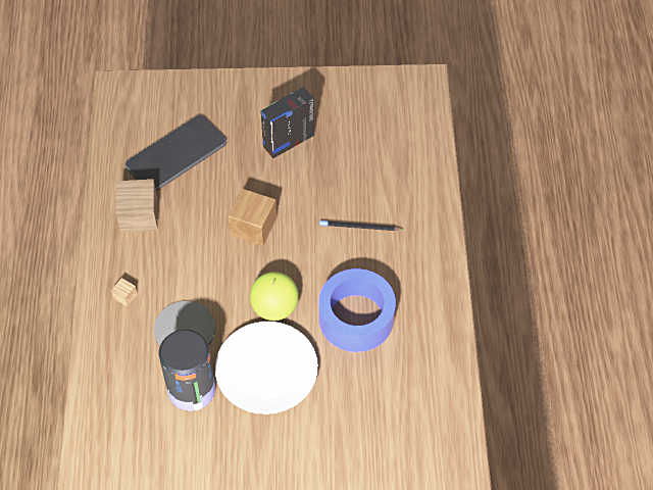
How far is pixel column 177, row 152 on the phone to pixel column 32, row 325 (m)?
0.73
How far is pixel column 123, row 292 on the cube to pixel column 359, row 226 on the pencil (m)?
0.36
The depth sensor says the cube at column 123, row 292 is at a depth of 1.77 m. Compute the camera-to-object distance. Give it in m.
1.77
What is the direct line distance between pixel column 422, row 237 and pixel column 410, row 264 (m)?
0.05
